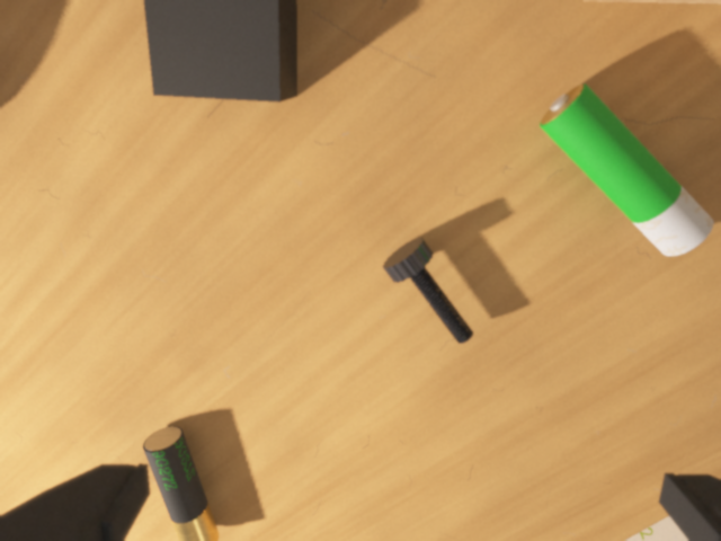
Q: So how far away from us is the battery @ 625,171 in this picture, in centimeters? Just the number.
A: 13.2
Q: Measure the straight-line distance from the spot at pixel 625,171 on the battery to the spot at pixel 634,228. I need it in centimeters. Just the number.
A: 2.6
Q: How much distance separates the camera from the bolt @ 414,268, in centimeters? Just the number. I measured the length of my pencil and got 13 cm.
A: 14.9
